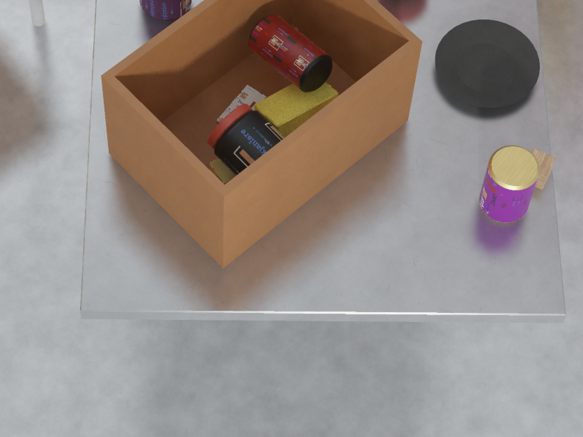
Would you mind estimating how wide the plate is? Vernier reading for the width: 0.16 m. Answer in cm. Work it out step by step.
Real size = 16.0 cm (from the question)
So the width is 16.0 cm.
